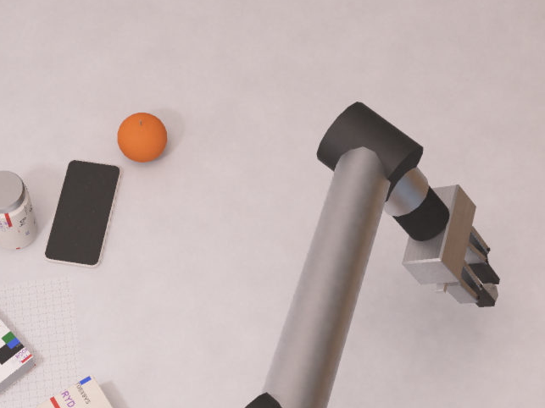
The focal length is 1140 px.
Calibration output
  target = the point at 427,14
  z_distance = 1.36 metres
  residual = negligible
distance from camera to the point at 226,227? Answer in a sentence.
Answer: The camera depth at the point at 226,227 is 1.21 metres.
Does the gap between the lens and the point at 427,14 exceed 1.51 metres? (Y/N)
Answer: N
